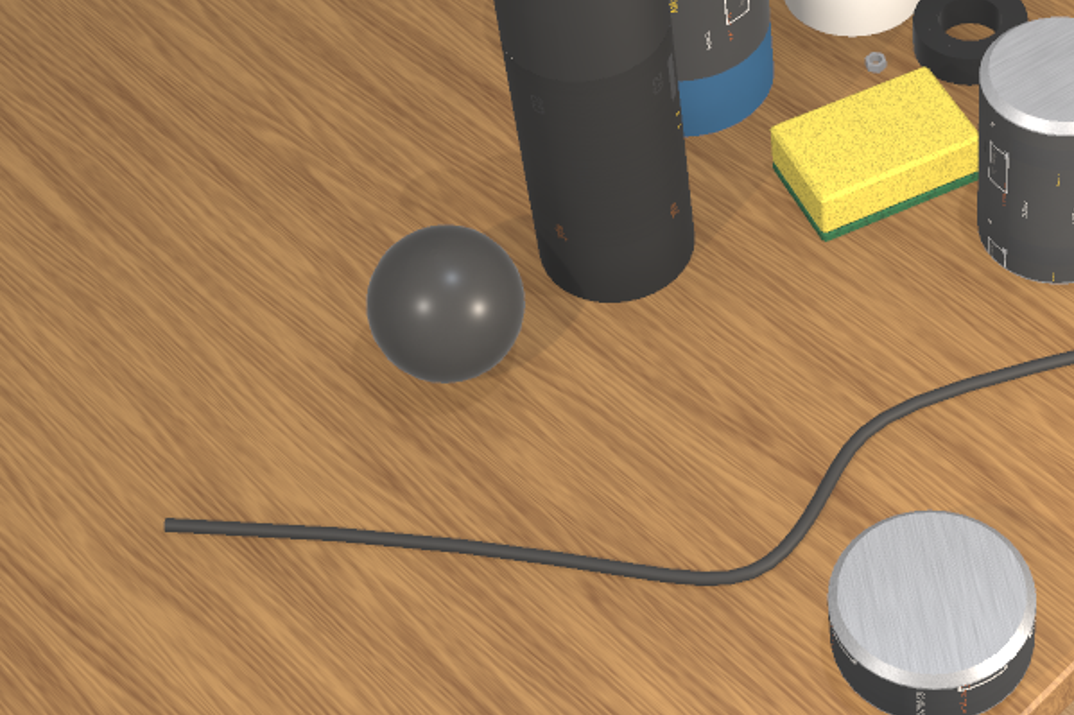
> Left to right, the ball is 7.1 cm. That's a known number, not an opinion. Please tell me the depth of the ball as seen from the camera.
110.6 cm
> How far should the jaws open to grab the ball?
7.1 cm
